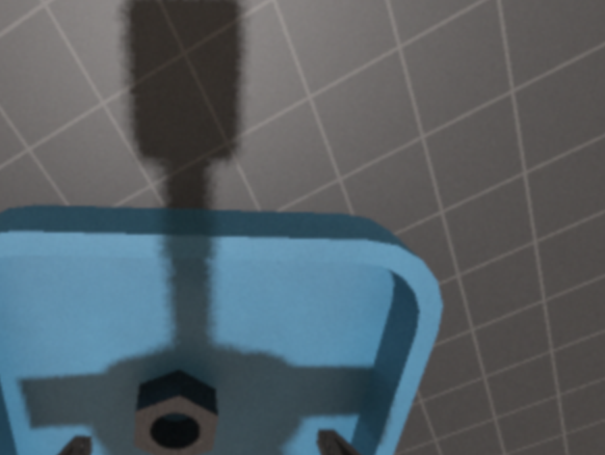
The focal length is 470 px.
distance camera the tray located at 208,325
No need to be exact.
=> 17 centimetres
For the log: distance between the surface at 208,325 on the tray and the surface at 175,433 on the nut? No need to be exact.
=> 5 centimetres
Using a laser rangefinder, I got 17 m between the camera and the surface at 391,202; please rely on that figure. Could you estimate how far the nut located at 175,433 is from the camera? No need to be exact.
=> 18 centimetres
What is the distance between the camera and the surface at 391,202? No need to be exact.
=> I think there's been a mix-up: it looks like 17 centimetres, not 17 m.
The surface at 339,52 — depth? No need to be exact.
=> 15 centimetres
